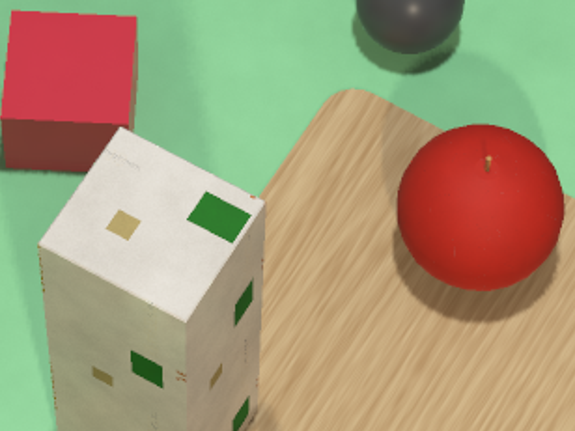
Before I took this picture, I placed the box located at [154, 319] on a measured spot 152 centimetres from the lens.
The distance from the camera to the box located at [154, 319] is 152 centimetres.
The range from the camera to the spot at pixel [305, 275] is 181 centimetres.
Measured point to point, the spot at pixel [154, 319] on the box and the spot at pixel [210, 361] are 8 centimetres apart.
